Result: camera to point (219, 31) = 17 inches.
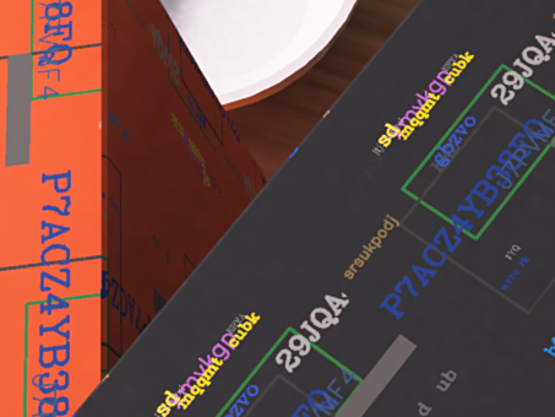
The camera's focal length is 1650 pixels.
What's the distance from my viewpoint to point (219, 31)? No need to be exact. 17 inches
